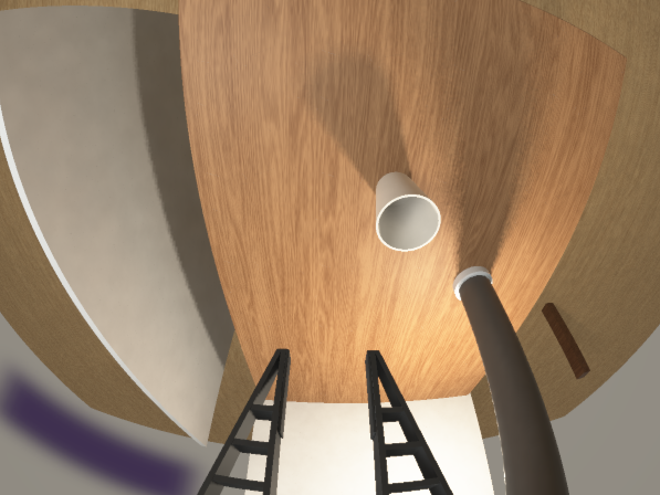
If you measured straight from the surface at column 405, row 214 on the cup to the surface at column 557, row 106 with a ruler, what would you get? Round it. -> 35 cm
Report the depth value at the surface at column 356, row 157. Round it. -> 44 cm
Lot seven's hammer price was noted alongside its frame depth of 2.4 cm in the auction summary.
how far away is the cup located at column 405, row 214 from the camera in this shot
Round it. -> 46 cm
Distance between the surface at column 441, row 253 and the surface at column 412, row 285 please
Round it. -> 10 cm
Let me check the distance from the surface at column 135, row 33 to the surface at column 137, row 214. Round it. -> 39 cm
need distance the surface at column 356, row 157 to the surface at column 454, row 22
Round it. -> 26 cm
